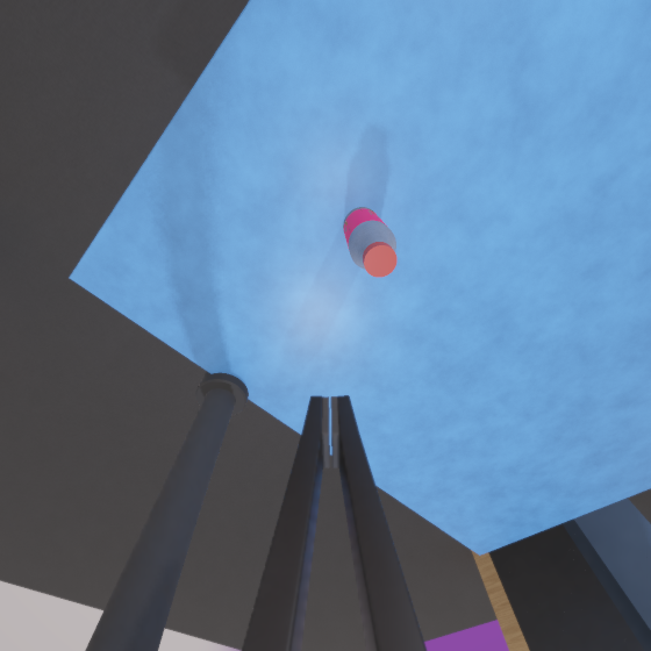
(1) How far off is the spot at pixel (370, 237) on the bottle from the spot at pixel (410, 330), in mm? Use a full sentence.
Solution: A straight line from the spot at pixel (370, 237) on the bottle to the spot at pixel (410, 330) would be 243 millimeters long.
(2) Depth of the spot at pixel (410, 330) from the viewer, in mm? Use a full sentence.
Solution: The range from the camera to the spot at pixel (410, 330) is 491 millimeters.
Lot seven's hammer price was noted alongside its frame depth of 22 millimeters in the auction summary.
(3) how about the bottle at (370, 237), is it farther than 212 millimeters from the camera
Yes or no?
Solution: Yes.
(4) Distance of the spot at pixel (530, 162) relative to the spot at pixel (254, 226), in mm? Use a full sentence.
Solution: A string stretched from the spot at pixel (254, 226) to the spot at pixel (530, 162) would measure 359 millimeters.
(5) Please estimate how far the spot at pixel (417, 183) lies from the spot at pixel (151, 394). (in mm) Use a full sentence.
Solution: From the spot at pixel (417, 183) to the spot at pixel (151, 394) it is 1781 millimeters.
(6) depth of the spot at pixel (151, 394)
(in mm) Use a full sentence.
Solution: The spot at pixel (151, 394) is at a depth of 1676 millimeters.
